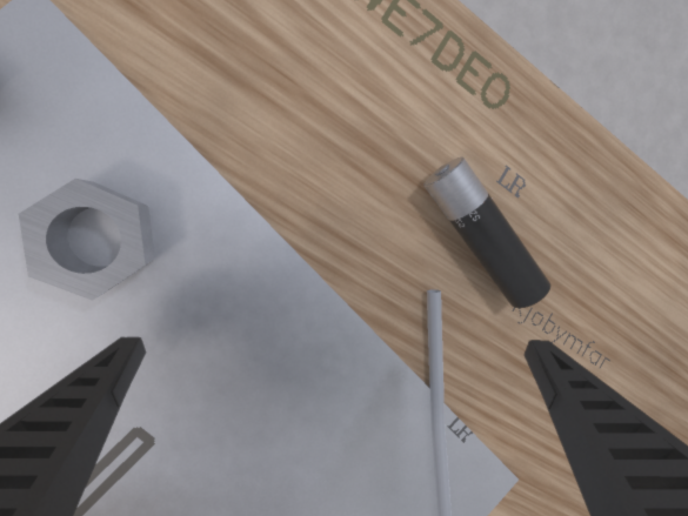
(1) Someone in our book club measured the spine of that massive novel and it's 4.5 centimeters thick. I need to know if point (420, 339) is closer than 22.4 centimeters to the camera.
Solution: Yes
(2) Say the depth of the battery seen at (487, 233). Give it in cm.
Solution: Around 16.5 centimeters
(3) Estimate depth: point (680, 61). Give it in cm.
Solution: Around 130.7 centimeters
